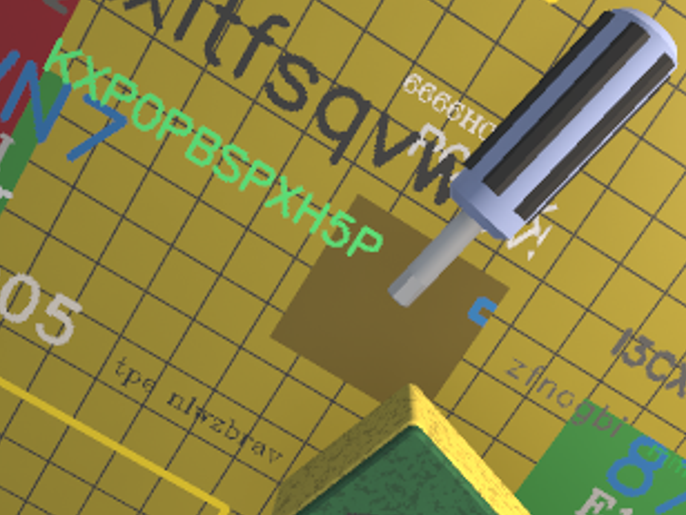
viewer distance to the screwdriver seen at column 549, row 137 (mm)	195
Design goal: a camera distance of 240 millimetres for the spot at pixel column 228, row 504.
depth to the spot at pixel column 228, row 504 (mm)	257
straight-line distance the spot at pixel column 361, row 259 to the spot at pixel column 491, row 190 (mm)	54
